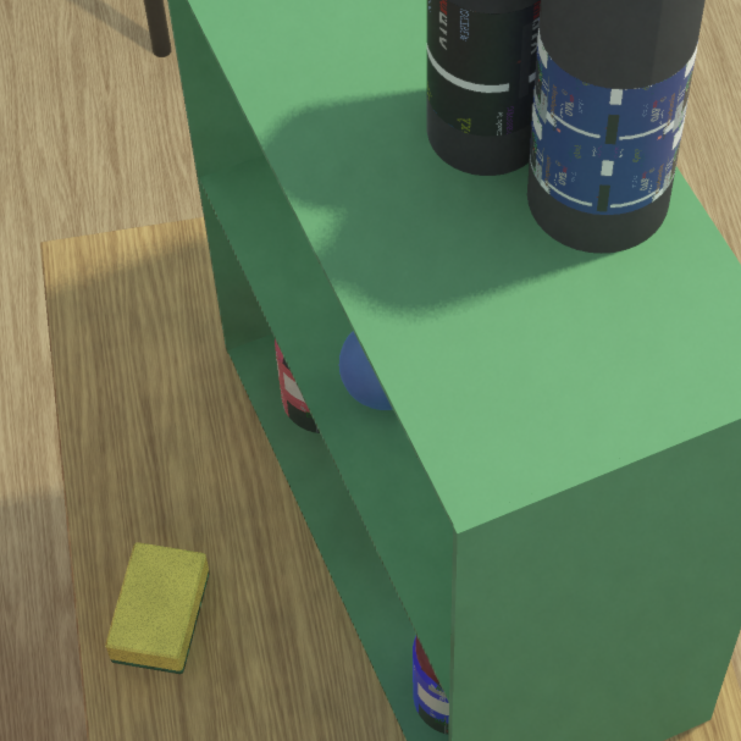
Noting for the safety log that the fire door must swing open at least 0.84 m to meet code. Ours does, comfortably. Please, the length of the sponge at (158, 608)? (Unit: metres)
0.1
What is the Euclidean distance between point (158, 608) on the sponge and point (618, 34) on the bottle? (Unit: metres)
0.76
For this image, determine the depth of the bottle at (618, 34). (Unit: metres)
1
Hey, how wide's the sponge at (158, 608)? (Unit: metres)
0.07
